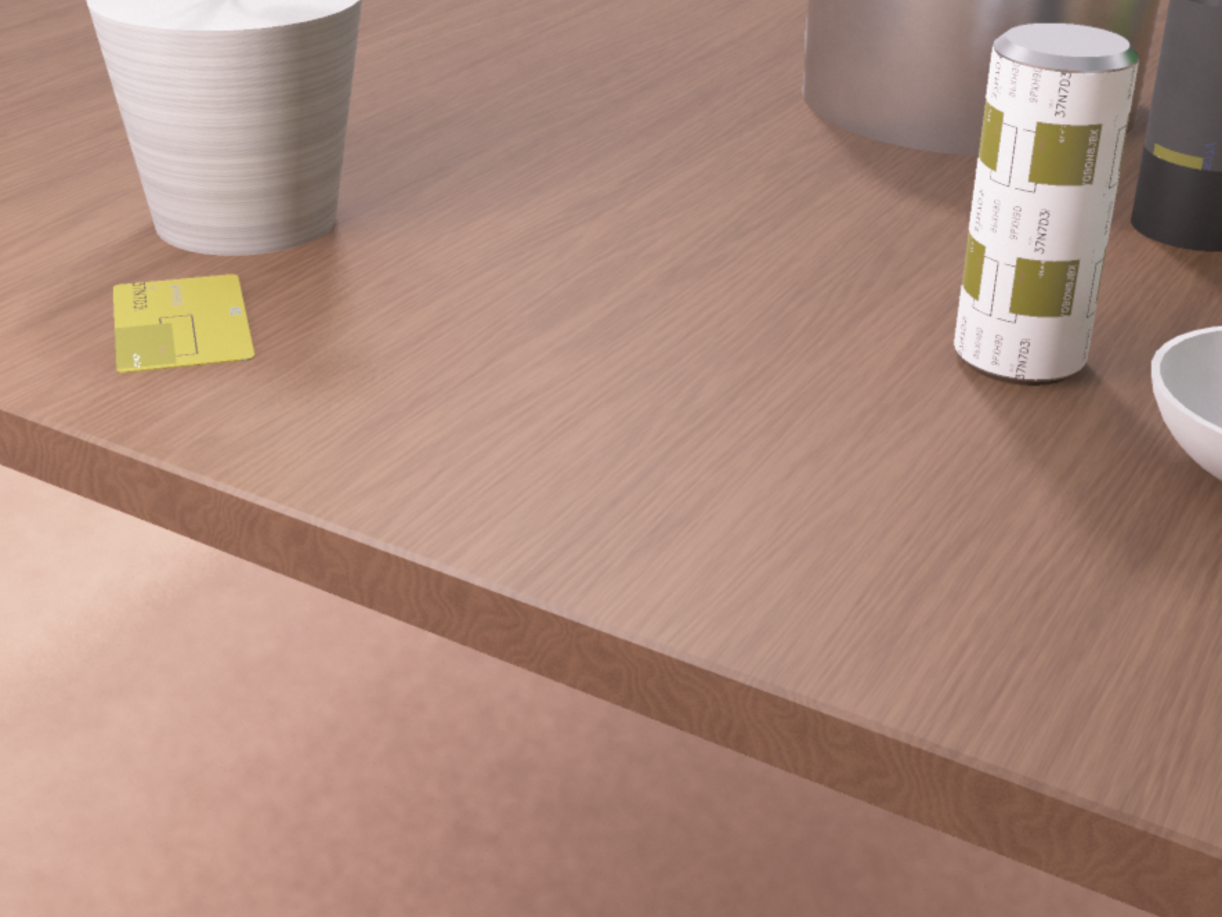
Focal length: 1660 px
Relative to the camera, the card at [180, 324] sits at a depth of 69.7 cm.
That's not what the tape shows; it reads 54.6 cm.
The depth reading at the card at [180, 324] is 54.6 cm.
